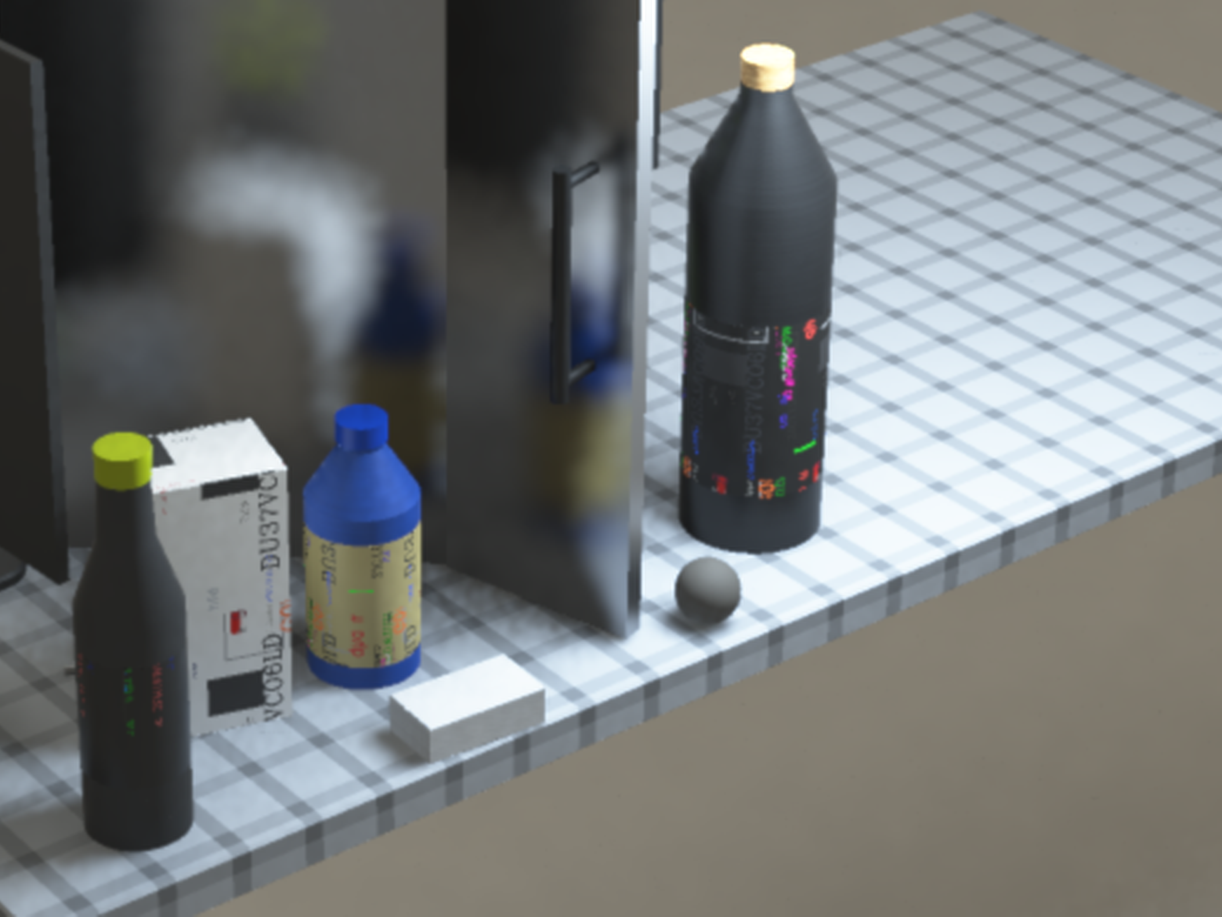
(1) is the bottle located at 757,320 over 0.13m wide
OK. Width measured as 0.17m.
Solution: yes
